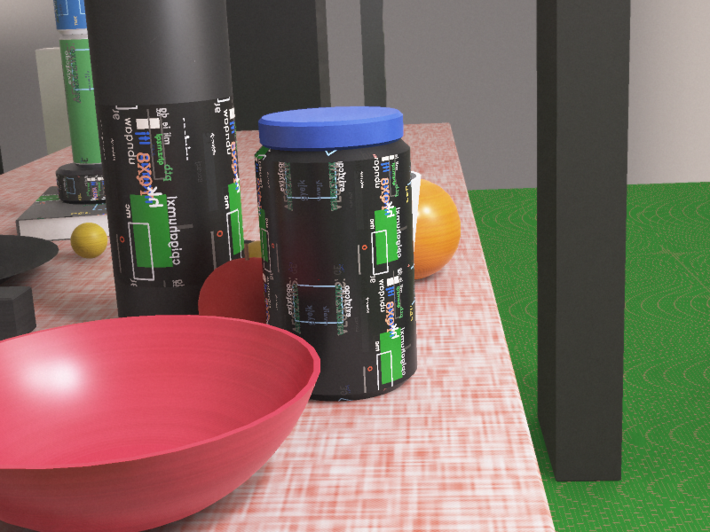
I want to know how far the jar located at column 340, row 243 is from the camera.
52.6 cm
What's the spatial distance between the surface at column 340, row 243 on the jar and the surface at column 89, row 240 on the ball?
42.9 cm
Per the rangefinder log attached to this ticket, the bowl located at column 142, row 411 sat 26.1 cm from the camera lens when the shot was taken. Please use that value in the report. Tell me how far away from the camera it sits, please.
26.1 cm
